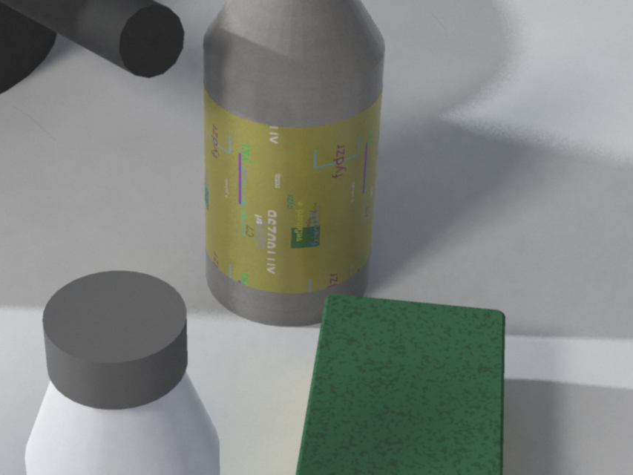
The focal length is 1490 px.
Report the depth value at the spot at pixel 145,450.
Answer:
approximately 12.4 inches
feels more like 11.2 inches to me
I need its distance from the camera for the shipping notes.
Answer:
approximately 12.4 inches
